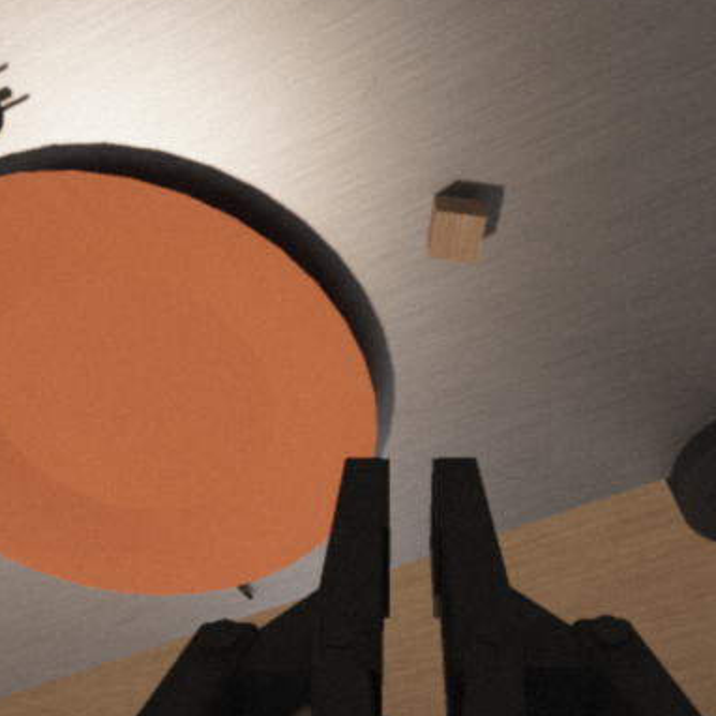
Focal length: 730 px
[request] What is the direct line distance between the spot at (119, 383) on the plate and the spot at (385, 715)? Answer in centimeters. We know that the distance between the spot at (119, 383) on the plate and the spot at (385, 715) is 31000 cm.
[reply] Roughly 174.4 cm. The 31000 cm figure must have the wrong number or unit.
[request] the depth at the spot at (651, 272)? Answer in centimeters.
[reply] 34.9 cm
